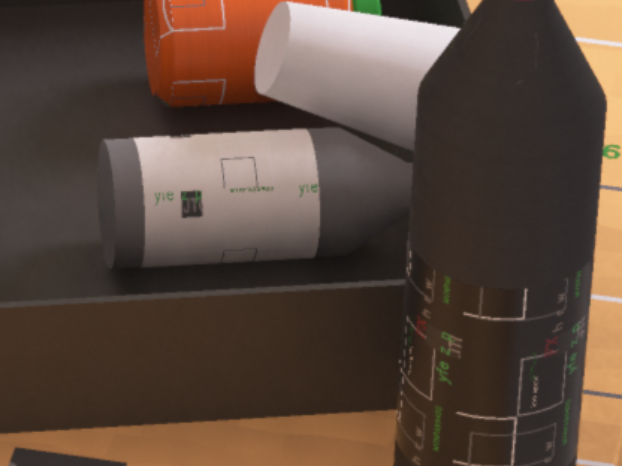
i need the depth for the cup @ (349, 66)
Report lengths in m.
2.98
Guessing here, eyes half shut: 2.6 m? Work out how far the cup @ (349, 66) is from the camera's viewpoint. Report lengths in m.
2.98
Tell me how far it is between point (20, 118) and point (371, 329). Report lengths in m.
0.32
